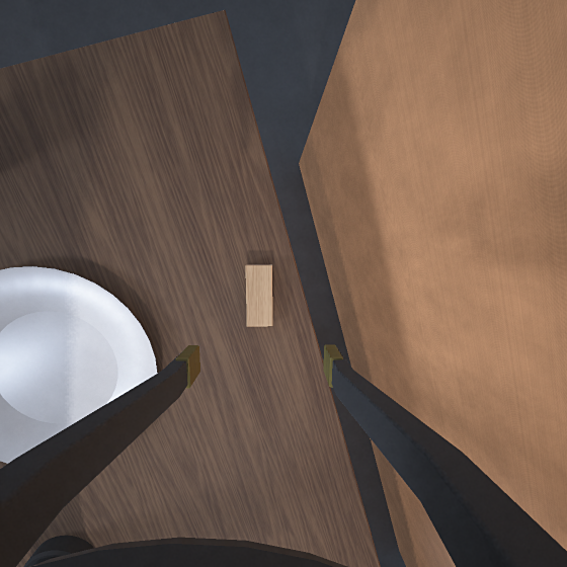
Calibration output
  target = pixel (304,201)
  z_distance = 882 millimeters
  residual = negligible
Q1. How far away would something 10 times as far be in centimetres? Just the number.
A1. 882

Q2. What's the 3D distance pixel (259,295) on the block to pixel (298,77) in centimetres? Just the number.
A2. 92.6

